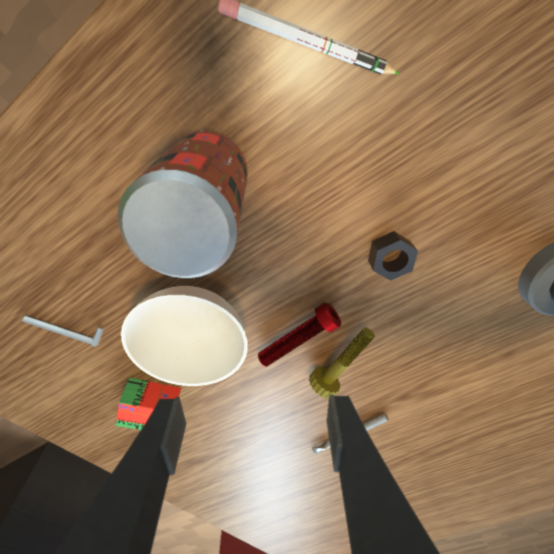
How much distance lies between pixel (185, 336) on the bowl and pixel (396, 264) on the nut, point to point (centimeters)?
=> approx. 24.3 centimetres
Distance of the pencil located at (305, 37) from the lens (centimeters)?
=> approx. 23.1 centimetres
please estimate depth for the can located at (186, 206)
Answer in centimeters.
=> approx. 17.7 centimetres
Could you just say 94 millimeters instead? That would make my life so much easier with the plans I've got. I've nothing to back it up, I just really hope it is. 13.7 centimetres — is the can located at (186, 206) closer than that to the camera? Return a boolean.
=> false
